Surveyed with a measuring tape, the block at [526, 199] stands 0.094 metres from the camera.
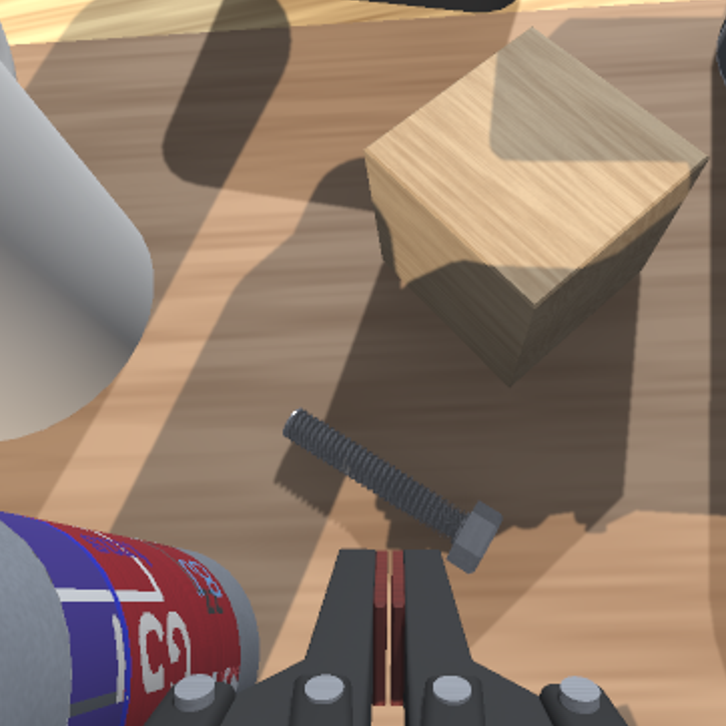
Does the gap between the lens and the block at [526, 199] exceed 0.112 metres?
No.
